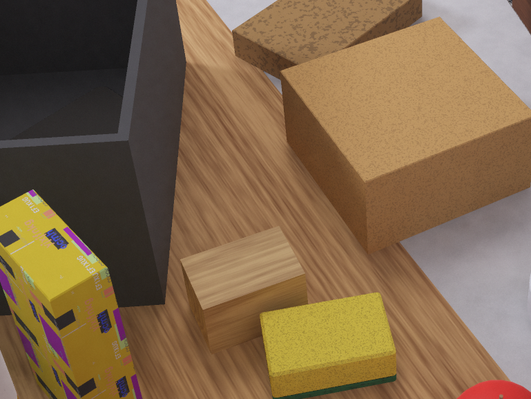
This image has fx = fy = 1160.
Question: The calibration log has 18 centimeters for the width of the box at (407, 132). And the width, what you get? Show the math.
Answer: Actual span ≈ 18.0 cm, as given
There's nothing to calculate: the width is 18.0 cm.
